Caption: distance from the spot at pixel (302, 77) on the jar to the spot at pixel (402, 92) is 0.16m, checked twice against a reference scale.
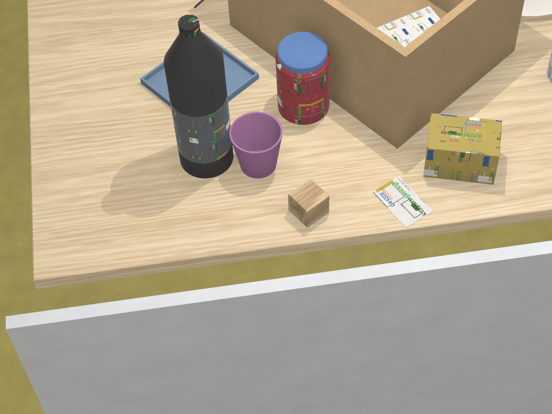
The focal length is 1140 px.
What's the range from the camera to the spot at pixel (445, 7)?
2.01m
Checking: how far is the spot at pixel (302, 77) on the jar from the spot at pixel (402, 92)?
0.16m
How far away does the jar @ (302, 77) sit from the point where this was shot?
1.78m
